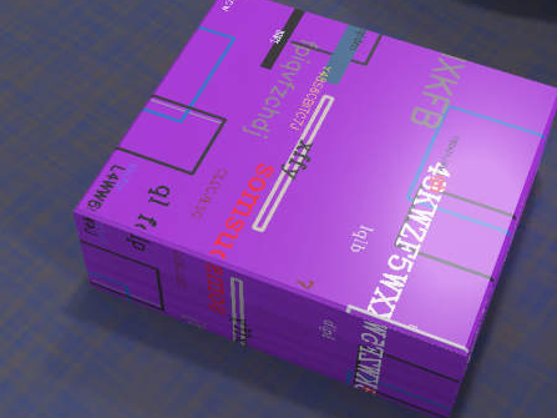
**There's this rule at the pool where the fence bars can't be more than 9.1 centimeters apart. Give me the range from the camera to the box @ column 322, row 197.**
22.8 centimeters

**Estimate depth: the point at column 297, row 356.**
23.4 centimeters

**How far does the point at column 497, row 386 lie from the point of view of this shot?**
23.6 centimeters

